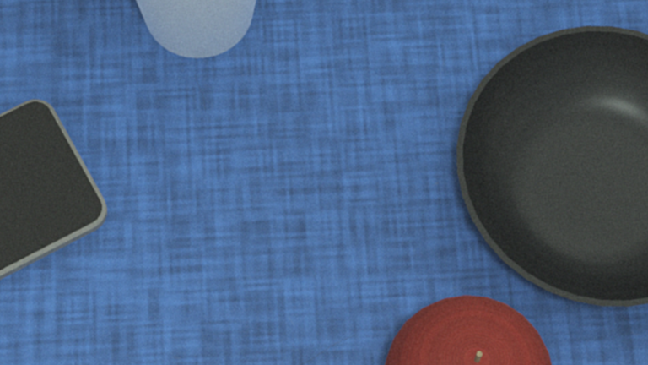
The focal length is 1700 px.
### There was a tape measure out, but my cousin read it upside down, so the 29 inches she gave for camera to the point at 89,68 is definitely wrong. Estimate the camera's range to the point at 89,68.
Approx. 34.7 inches

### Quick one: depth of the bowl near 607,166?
Approx. 34 inches

